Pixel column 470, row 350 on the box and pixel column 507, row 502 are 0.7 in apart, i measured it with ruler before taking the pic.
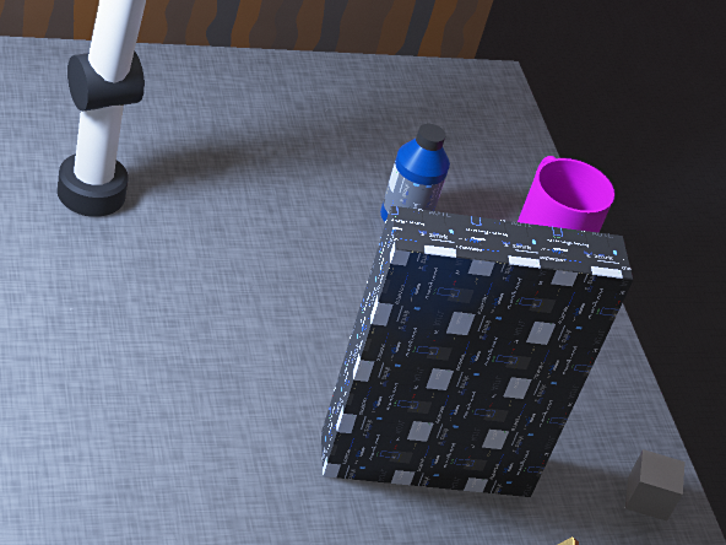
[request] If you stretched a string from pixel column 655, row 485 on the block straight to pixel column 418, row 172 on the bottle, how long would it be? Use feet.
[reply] 1.4 feet.
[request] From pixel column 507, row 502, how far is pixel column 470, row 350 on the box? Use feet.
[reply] It looks closer to 0.7 feet, so I'd double-check that 0.7 in.
